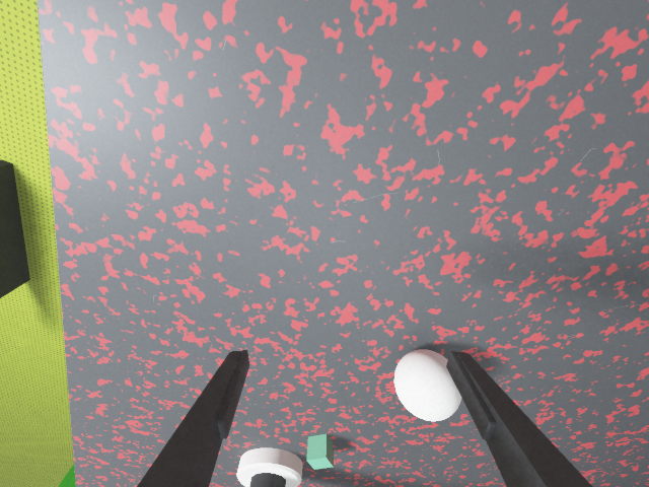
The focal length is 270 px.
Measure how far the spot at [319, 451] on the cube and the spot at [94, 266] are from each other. 31.8 cm
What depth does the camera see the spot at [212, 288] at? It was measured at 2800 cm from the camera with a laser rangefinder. 2800 cm can't be right. It looks like about 22.9 cm.
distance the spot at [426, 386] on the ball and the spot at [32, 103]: 144.2 cm
